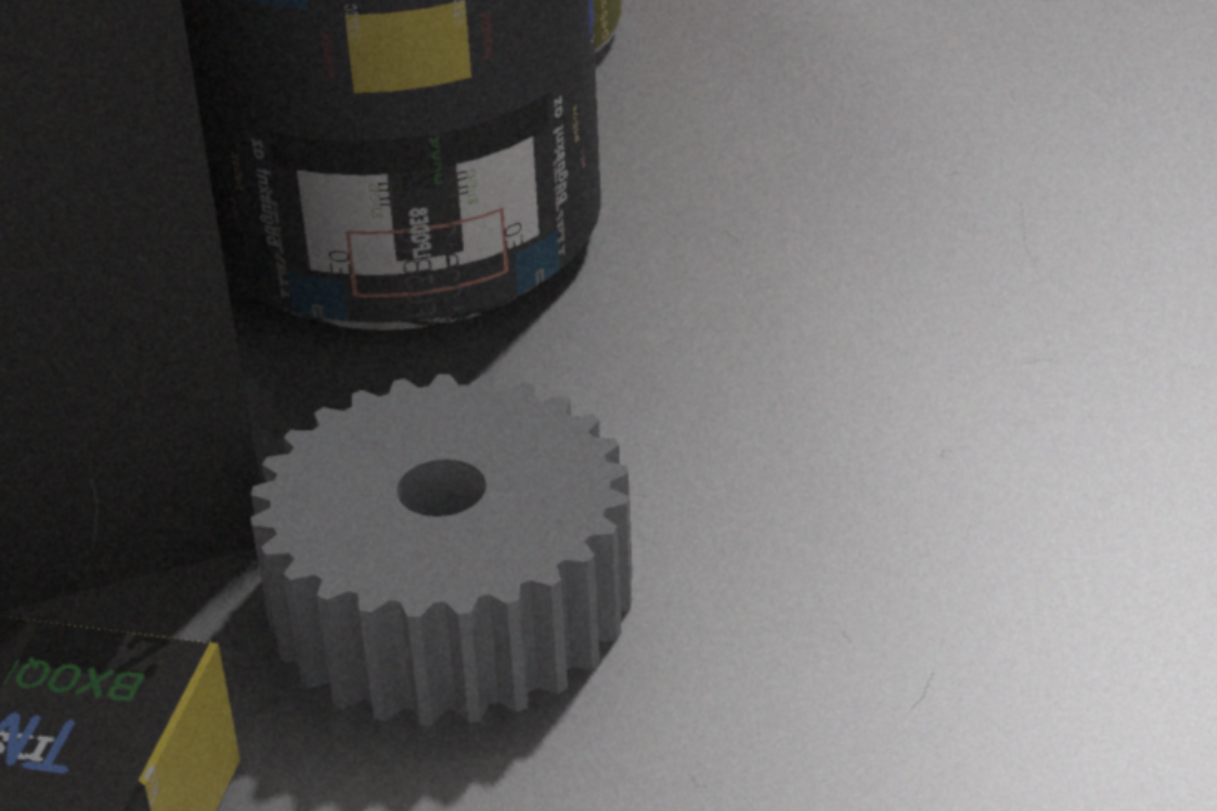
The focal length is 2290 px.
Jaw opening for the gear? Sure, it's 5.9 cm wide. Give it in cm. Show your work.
True size: about 5.9 cm (as stated)
No estimate is needed, so the answer is 5.9 cm.
